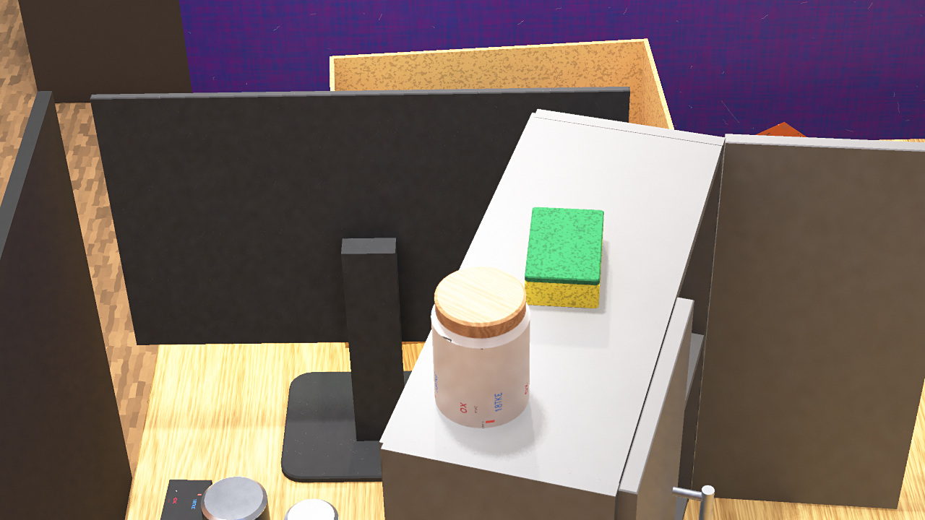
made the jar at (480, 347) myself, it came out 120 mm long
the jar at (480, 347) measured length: 120 mm
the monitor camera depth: 1750 mm
